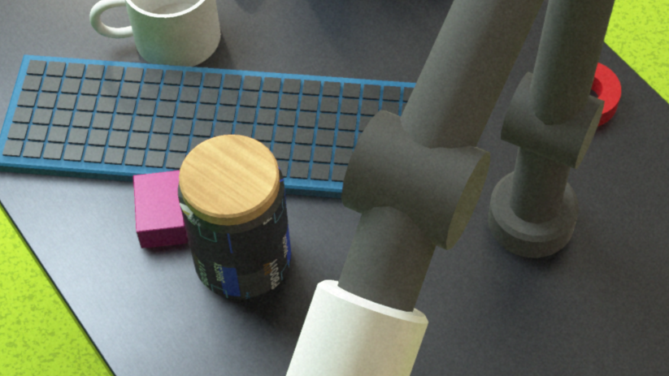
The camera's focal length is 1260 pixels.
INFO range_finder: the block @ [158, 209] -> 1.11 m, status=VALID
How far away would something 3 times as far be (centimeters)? 333 cm
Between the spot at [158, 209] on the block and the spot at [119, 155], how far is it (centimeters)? About 8.1 cm
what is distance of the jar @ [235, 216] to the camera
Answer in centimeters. About 98.1 cm
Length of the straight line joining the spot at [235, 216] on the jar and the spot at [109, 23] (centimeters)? About 37.2 cm
